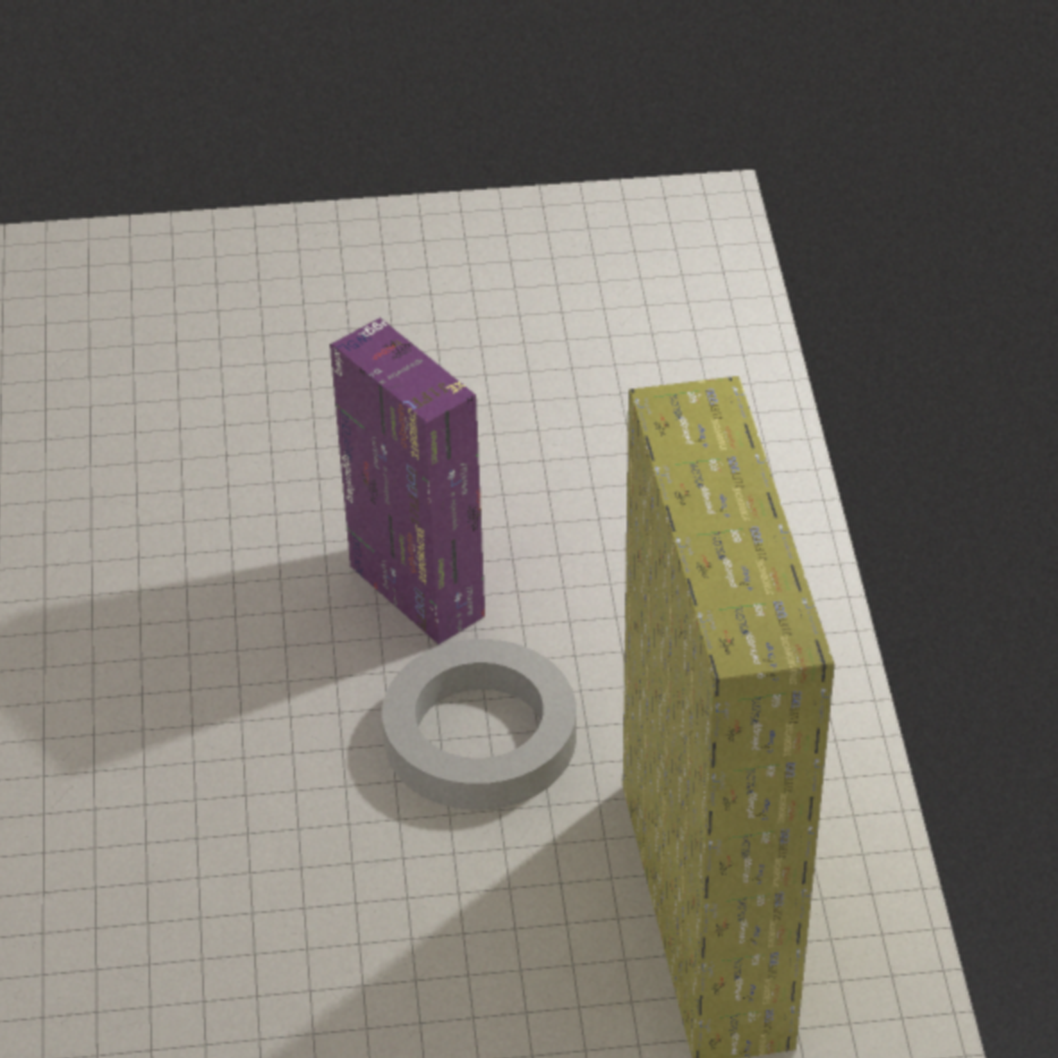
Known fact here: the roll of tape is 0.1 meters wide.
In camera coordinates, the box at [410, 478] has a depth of 1.4 meters.
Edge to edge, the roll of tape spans 0.1 meters.
